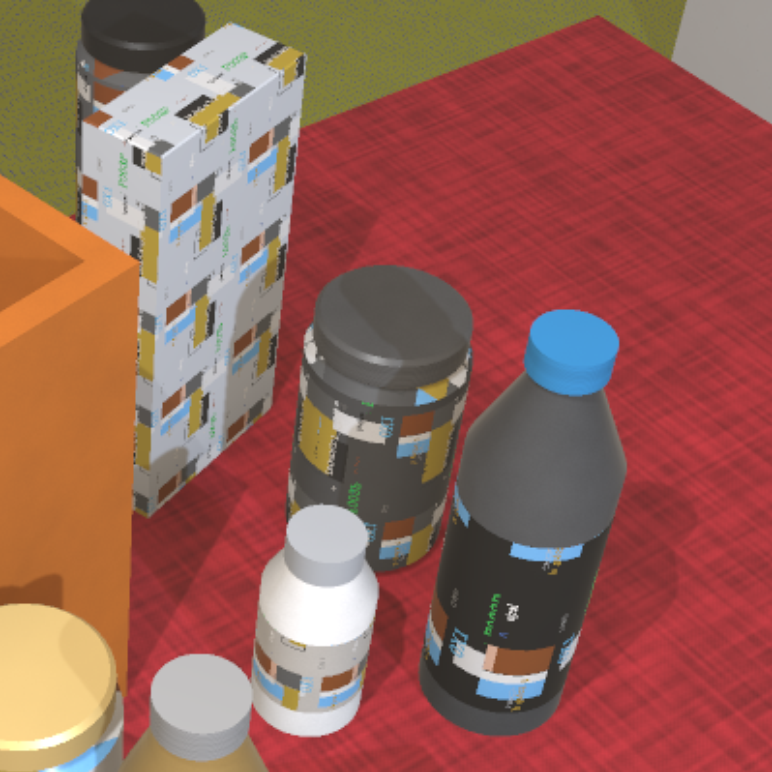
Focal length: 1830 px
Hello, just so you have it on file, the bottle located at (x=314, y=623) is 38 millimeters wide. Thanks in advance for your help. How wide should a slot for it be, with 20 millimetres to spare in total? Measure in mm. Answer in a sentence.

It works out to 58 millimetres.

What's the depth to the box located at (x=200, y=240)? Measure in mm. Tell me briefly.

Depth: 633 millimetres.

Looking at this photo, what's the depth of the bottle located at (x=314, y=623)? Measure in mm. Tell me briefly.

591 millimetres.

